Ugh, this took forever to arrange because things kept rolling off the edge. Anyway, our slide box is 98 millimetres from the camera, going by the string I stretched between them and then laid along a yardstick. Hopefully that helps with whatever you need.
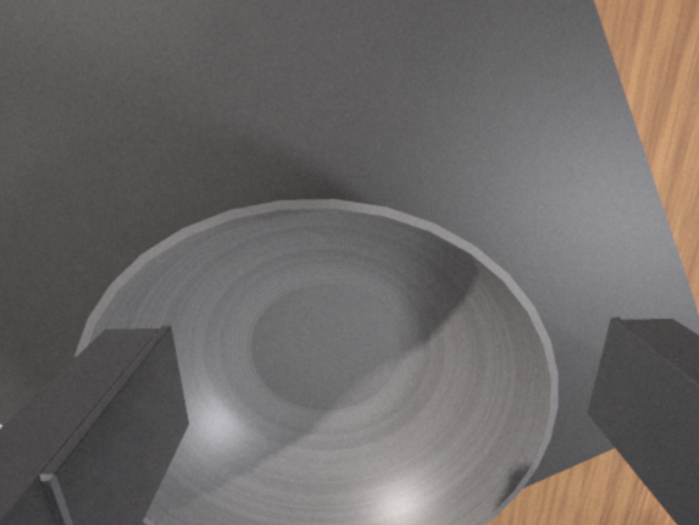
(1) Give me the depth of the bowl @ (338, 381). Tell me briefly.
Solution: I'd estimate 226 millimetres.
